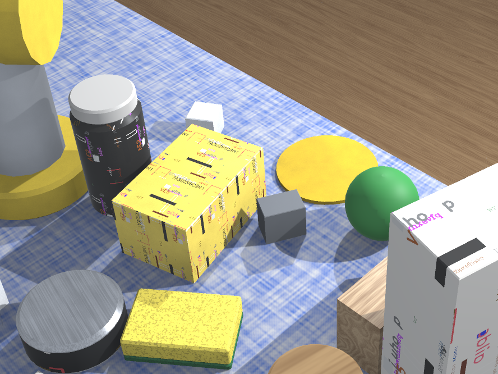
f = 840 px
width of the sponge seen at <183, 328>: 6 cm
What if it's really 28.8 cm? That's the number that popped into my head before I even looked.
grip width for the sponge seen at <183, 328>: 6 cm
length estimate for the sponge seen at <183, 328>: 9 cm
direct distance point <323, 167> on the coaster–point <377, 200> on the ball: 12.8 cm
